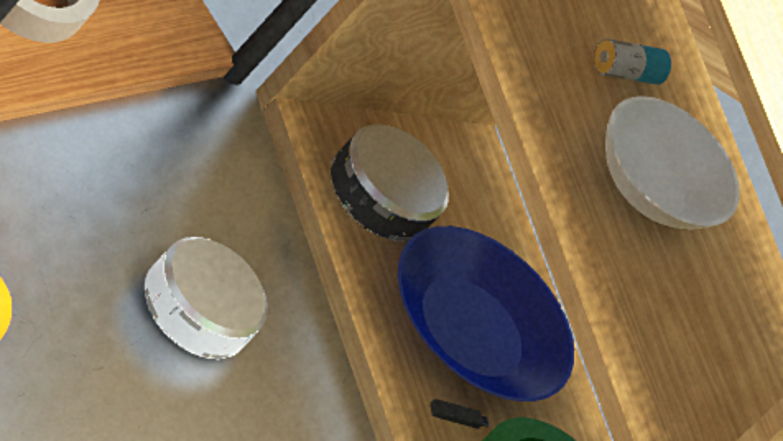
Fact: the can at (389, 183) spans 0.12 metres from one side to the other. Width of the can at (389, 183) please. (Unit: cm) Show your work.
Physical span = 12.0 cm (your figure)
Answer: 12.0 cm
